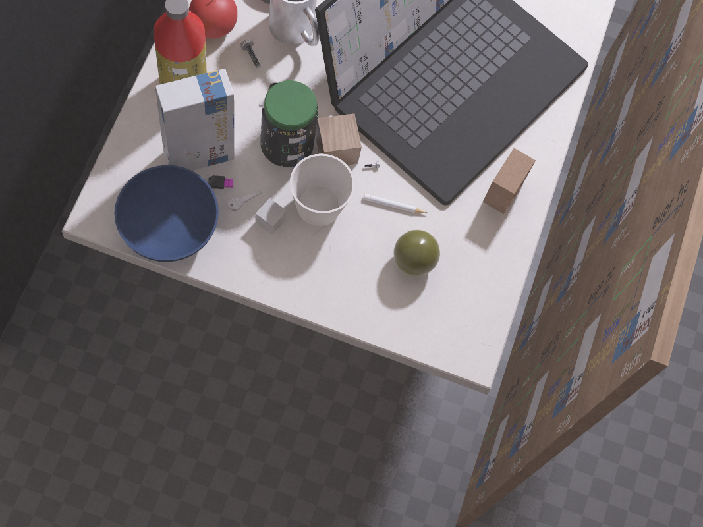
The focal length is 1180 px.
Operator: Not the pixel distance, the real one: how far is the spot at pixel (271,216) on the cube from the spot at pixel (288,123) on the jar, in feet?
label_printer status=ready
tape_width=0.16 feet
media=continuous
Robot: ~0.4 feet
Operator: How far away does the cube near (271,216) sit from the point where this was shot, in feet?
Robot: ~5.3 feet
